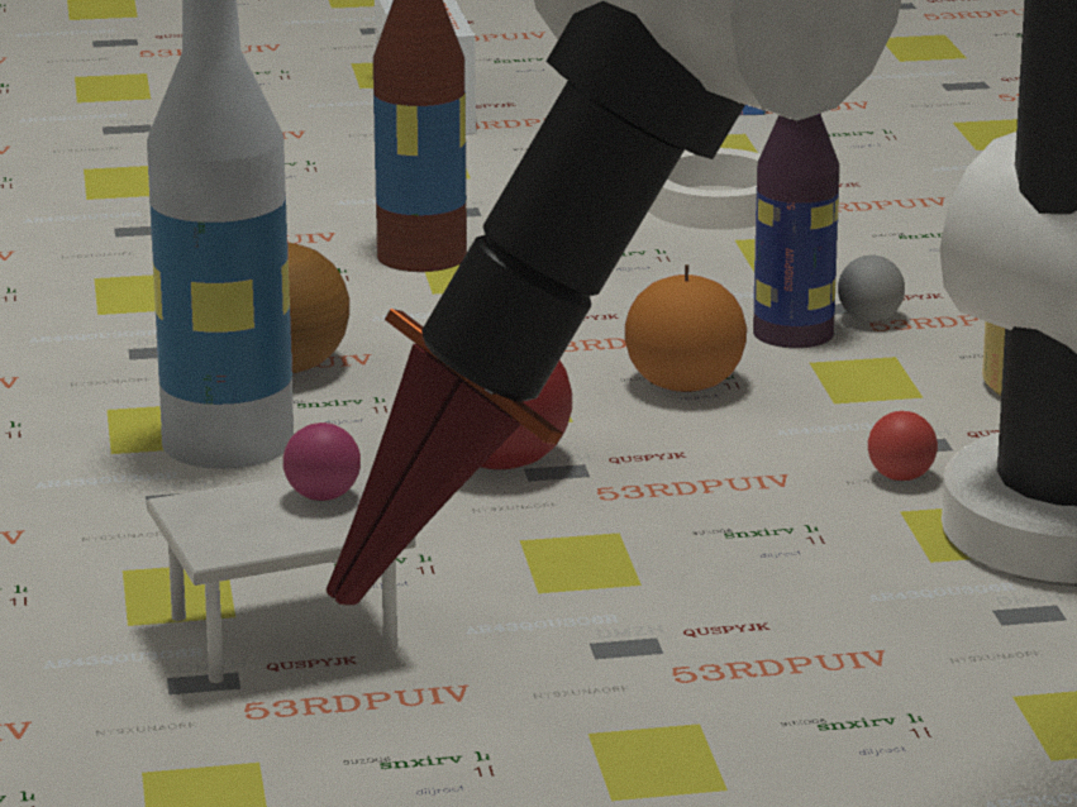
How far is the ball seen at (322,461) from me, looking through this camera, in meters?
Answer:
1.63
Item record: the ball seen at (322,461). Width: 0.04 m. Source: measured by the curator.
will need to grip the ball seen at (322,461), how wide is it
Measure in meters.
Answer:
0.04
